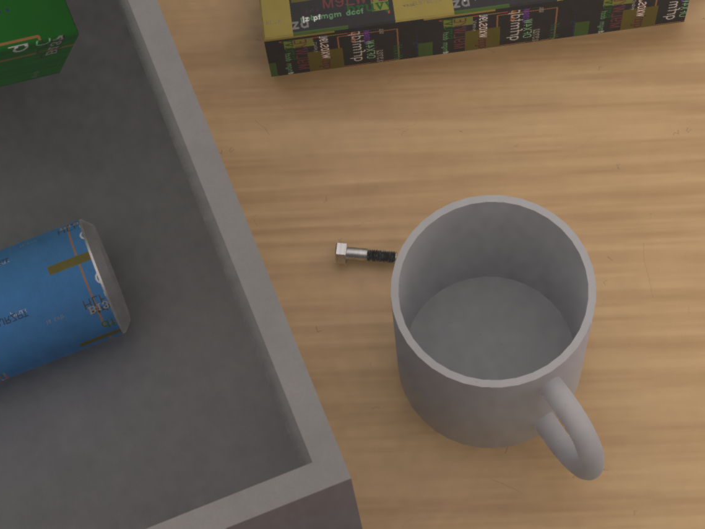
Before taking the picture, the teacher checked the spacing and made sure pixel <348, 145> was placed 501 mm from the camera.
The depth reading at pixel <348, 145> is 501 mm.
